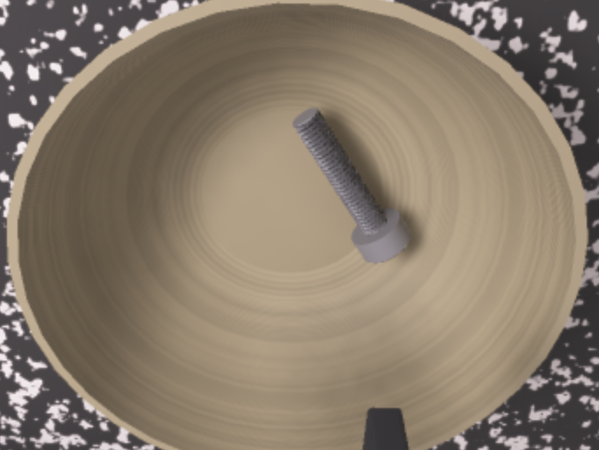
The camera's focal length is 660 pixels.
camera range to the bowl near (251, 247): 254 mm.
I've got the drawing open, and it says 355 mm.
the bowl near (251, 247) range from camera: 355 mm.
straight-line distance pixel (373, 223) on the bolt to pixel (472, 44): 117 mm.
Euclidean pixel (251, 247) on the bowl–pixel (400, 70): 123 mm.
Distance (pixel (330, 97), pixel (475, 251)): 100 mm.
